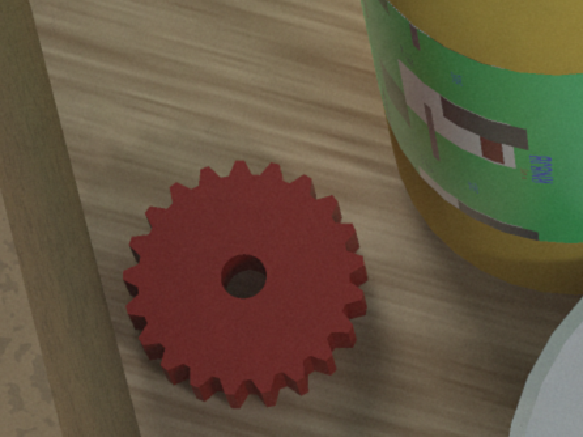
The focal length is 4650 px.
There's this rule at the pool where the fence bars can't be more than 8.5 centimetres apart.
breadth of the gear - 5 centimetres
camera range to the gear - 92 centimetres
